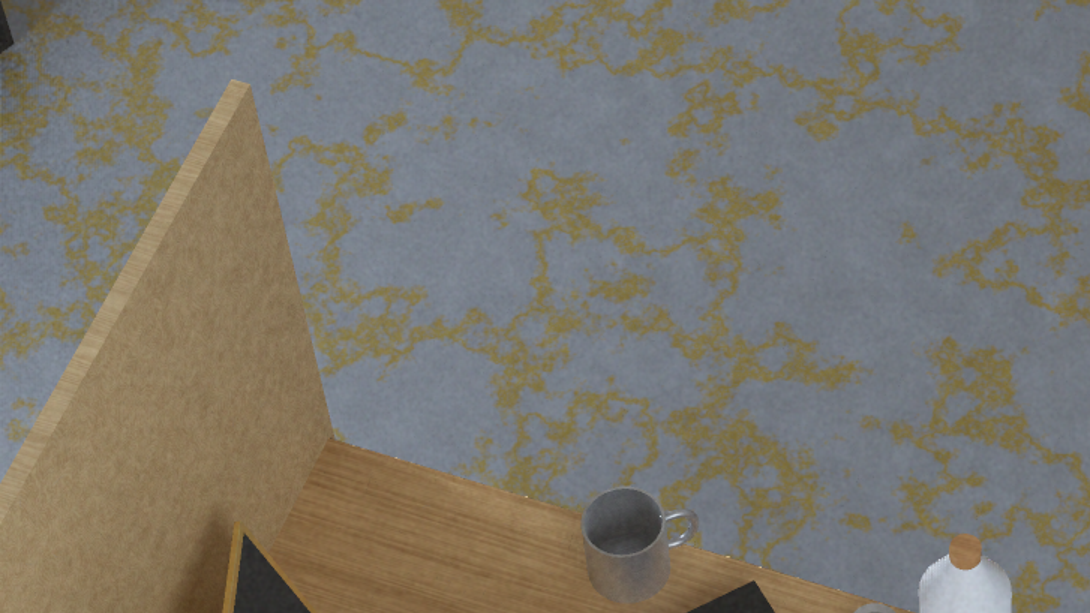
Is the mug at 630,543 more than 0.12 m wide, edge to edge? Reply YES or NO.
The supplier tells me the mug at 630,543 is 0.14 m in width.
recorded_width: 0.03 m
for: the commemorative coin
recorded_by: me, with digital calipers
YES
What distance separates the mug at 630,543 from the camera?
5.46 m
